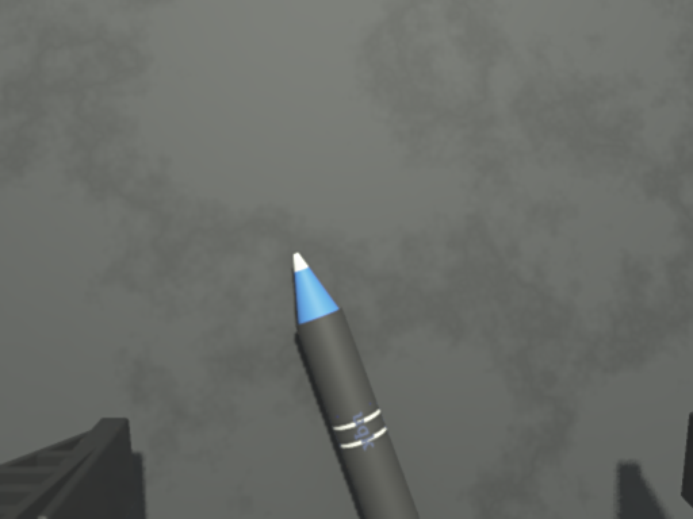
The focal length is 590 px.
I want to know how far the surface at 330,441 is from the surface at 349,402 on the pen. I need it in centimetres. 1.5 centimeters
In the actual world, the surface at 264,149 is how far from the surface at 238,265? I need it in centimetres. 2.7 centimeters
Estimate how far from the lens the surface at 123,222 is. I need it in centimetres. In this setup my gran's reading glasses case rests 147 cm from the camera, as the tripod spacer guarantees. 13.1 centimeters
